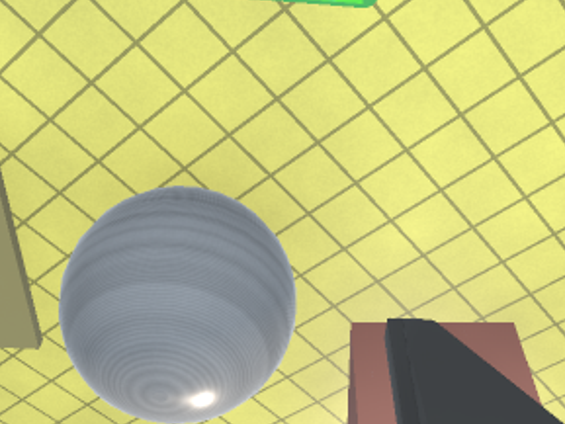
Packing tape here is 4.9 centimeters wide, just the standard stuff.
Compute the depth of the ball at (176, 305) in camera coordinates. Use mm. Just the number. 140
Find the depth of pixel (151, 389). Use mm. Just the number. 144
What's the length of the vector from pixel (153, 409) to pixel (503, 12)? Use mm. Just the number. 116
